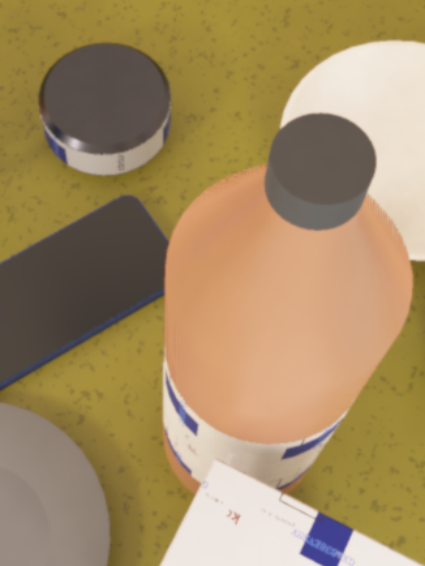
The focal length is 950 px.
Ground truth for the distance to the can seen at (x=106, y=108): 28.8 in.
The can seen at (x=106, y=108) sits 28.8 in from the camera.
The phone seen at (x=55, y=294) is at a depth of 27.7 in.
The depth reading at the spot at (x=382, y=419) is 27.1 in.
